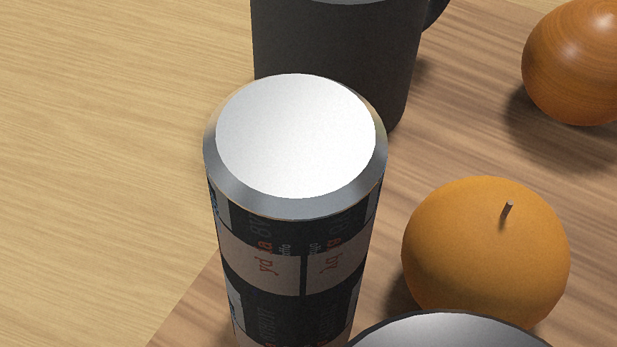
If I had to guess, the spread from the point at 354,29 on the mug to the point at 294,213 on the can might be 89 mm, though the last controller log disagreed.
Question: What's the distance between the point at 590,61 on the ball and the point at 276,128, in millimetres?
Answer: approximately 199 mm

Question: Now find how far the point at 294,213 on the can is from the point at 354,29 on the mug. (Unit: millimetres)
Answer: approximately 132 mm

